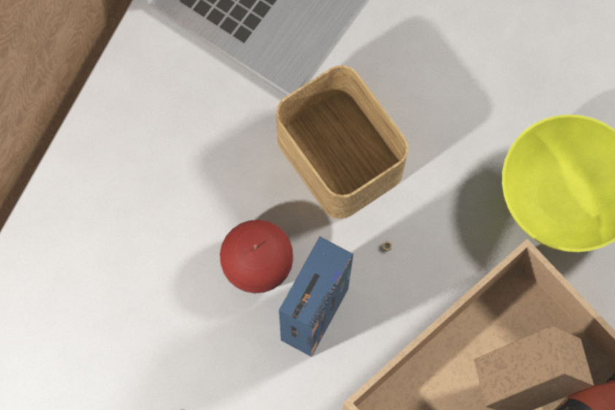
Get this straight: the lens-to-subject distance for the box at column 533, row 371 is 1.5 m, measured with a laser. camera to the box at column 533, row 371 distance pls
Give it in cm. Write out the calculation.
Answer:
Depth = 150.0 cm (your figure)
So the depth is 150.0 cm.
